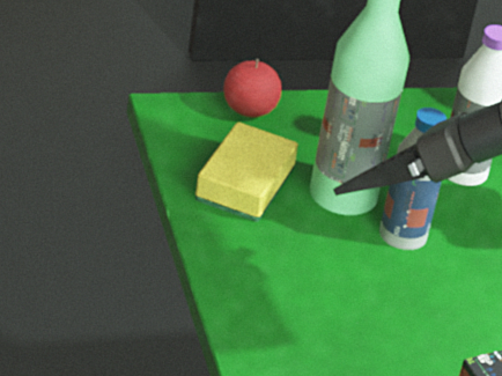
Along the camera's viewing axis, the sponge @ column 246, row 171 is 1.87 m out.
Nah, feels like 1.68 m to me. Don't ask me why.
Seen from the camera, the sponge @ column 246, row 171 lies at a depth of 1.87 m.
